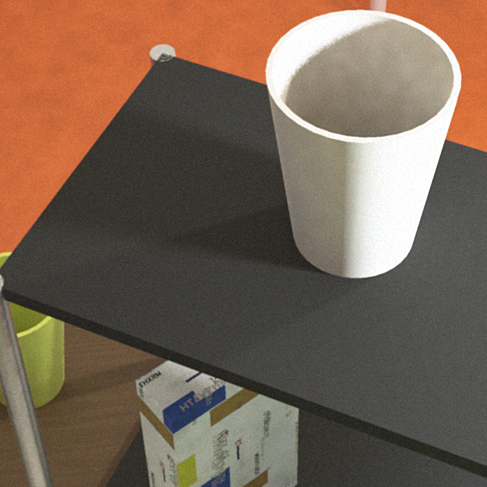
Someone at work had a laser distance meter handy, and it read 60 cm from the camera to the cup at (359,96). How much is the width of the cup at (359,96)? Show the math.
Depth ≈ 60.0 cm (your figure)
Edge pixels: (272, 116), (435, 166)
Size in pixels = √((435 − 272)² + (166 − 116)²) = 170 px
Focal length ≈ 1320 px
Real size = depth × size in pixels ÷ focal length = 60.0 × 170 ÷ 1320 = 7.7 cm
